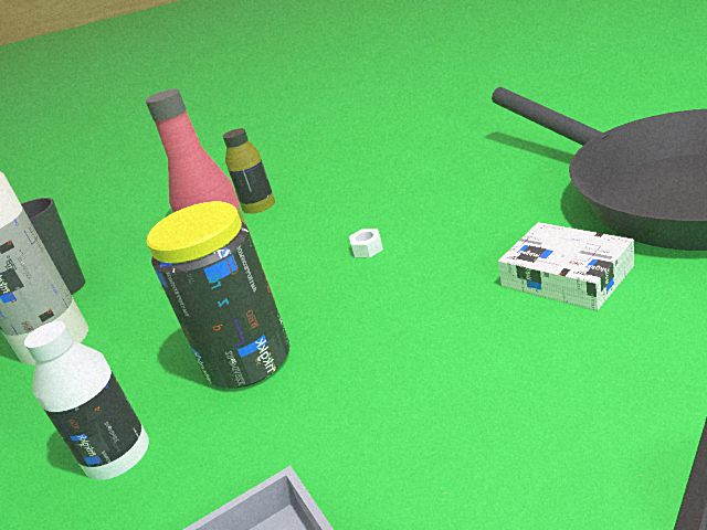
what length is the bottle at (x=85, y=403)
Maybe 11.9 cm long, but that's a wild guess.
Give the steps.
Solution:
Depth ≈ 51.2 cm
Edges: (39, 327), (126, 470)
Apparent size = √((126 - 39)² + (470 - 327)²) = 167 px
Focal length ≈ 670 px
Physical size = depth × apparent size / focal length = 51.2 × 167 / 670 = 12.8 cm
